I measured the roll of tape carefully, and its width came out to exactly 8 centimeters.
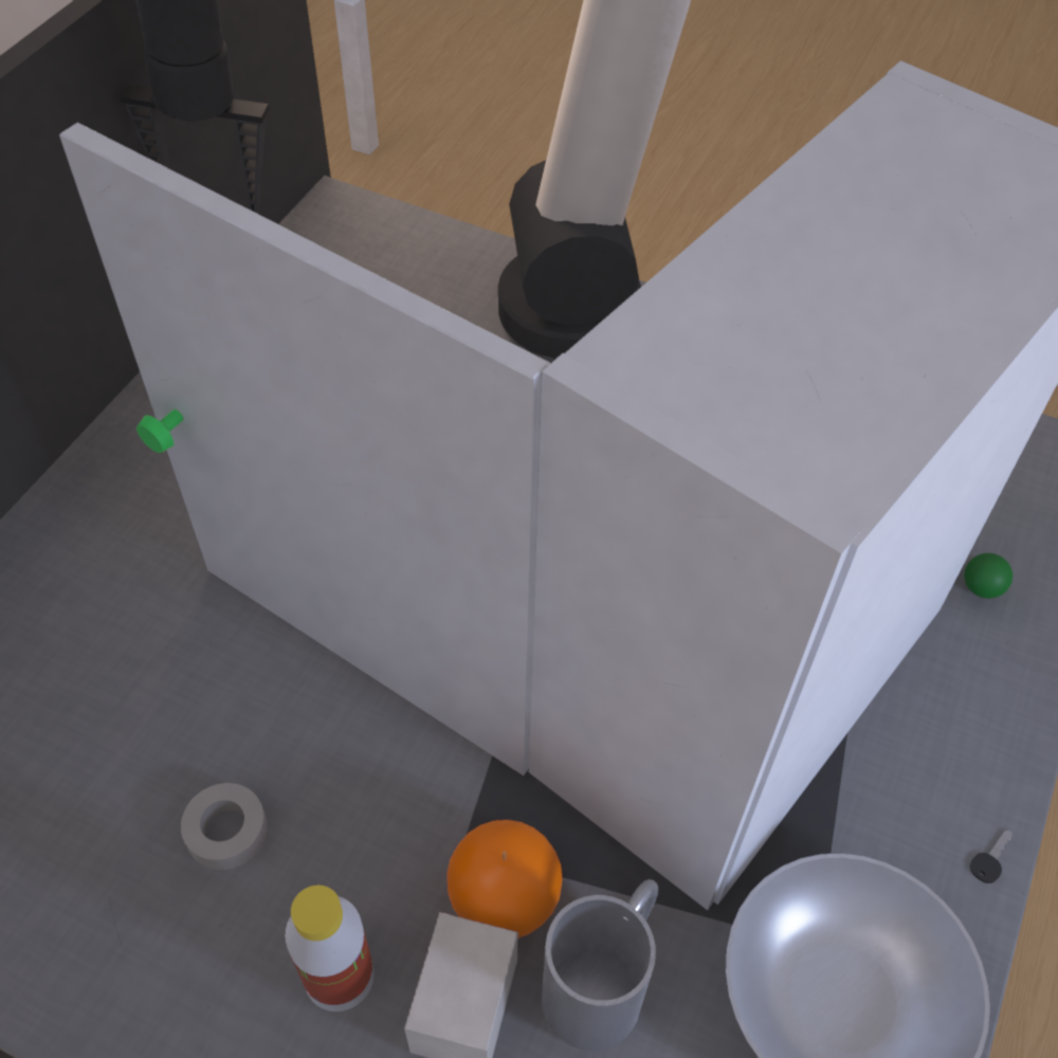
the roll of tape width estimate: 8 centimeters
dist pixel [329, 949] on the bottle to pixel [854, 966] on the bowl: 50 centimeters
